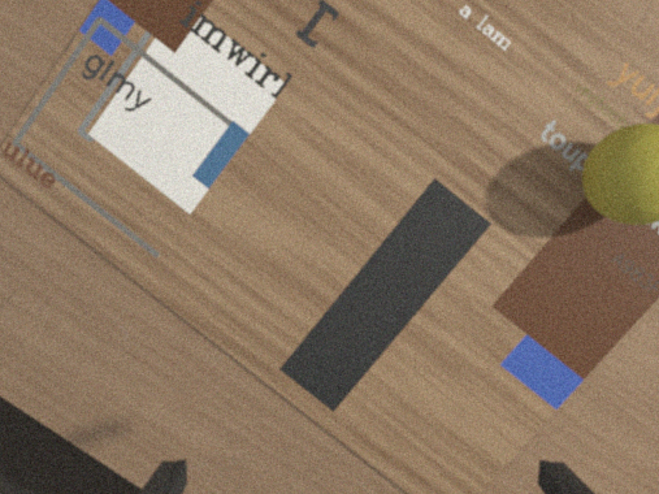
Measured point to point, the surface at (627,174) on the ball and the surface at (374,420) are 16.1 centimetres apart.
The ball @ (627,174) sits 18.9 centimetres from the camera.
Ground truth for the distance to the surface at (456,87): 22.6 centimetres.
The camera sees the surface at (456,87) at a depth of 22.6 centimetres.
